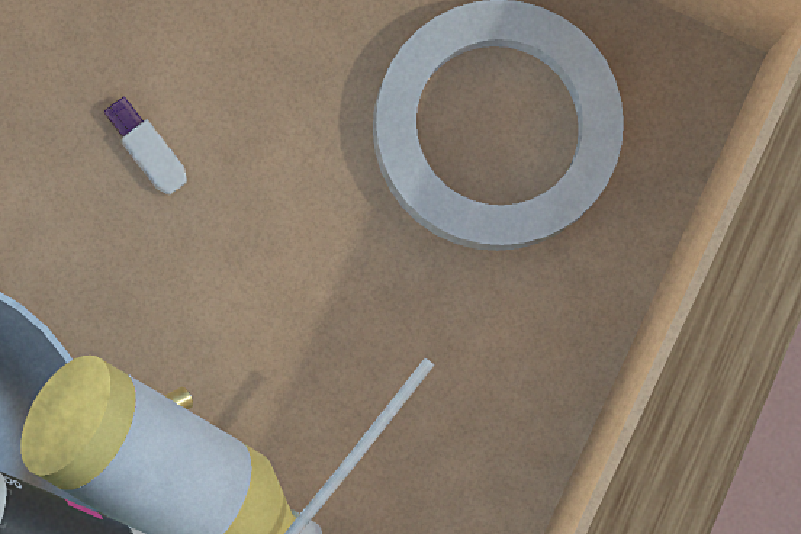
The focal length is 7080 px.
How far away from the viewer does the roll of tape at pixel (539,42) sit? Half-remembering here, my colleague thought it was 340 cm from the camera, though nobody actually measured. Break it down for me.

Physical span ≈ 11.4 cm
Opposite edges: (409, 213), (585, 36)
Apparent span = √((585 - 409)² + (213 - 36)²) = 250 px
Depth = focal length · physical span / apparent span = 7080 · 11.4 / 250 = 322.8 cm
